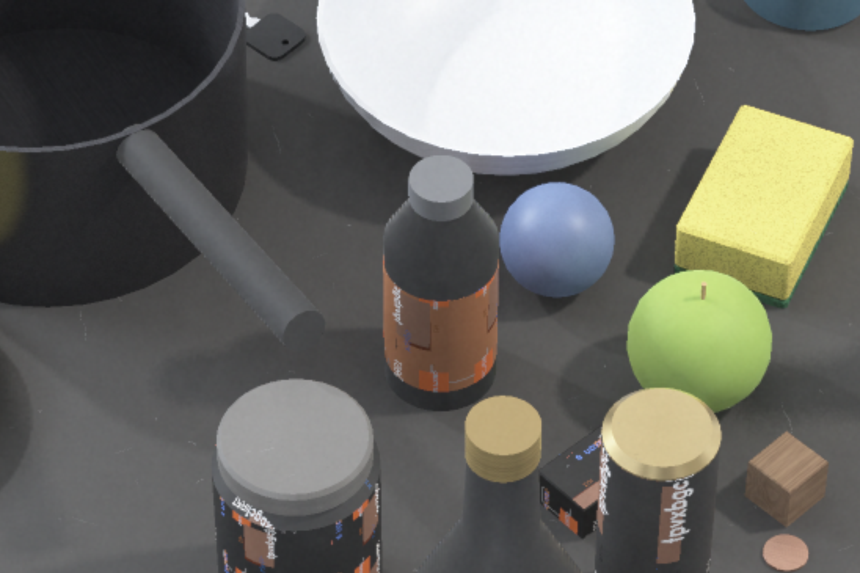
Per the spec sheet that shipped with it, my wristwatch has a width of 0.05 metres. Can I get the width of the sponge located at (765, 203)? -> Around 0.07 metres
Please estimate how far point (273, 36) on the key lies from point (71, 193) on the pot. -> Around 0.22 metres
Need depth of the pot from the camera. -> Around 1.97 metres
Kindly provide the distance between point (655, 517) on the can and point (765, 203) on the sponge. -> Around 0.27 metres
